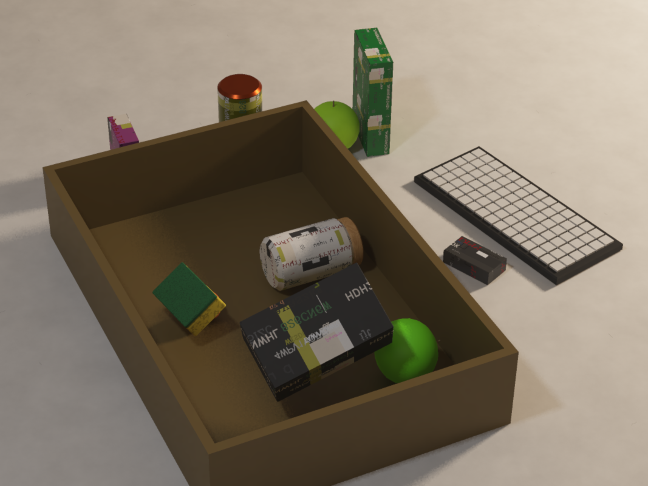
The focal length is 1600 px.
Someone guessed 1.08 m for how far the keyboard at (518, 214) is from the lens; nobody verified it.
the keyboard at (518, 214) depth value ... 2.3 m
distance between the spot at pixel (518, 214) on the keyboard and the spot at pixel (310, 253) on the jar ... 0.34 m
